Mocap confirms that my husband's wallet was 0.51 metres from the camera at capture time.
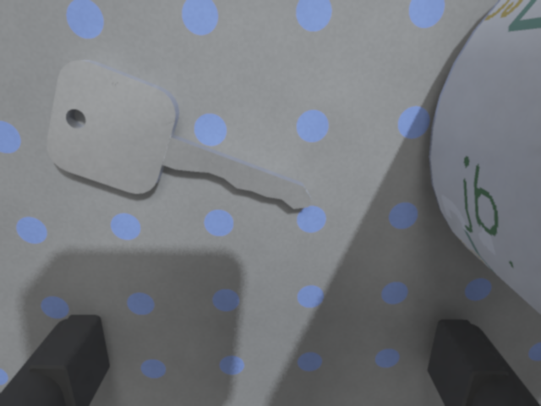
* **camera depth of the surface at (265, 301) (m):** 0.1
